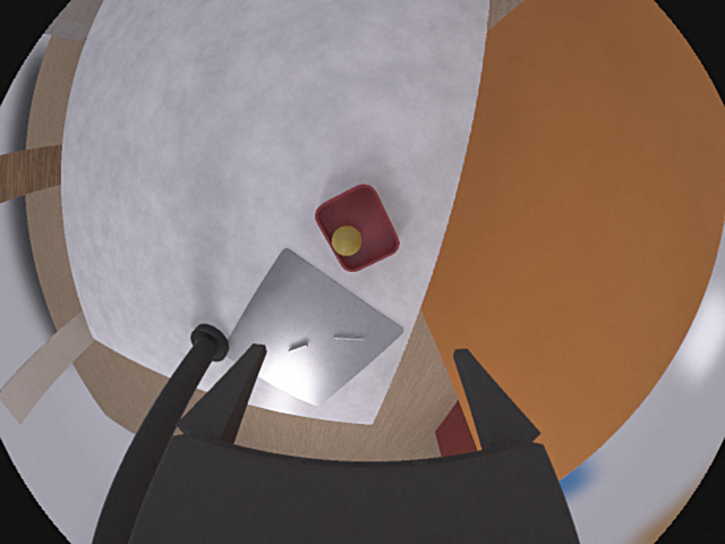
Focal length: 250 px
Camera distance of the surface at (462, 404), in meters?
0.676m
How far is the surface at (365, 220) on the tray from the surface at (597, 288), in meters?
0.445m
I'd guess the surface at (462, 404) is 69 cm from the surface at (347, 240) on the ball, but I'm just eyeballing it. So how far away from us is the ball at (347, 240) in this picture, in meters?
0.33m
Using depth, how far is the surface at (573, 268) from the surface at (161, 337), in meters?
0.941m
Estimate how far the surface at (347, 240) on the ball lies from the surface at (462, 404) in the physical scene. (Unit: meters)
0.675m
